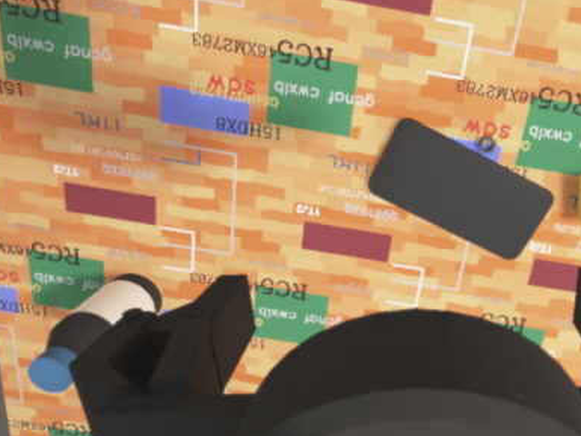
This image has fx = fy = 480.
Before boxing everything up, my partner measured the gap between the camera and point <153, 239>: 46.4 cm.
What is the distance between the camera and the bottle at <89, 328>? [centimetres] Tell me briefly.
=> 40.7 cm.
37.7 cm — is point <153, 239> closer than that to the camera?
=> no
